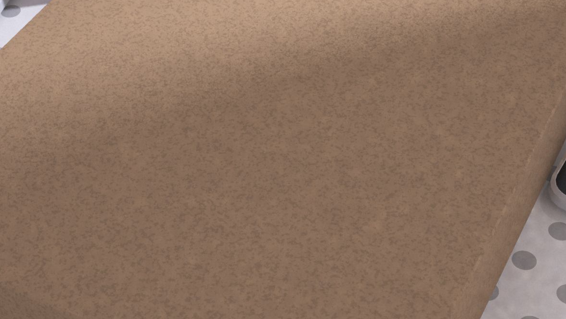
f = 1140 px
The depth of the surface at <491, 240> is 394 mm.
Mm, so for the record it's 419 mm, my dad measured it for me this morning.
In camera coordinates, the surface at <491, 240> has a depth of 419 mm.
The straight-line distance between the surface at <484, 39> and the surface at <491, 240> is 110 mm.
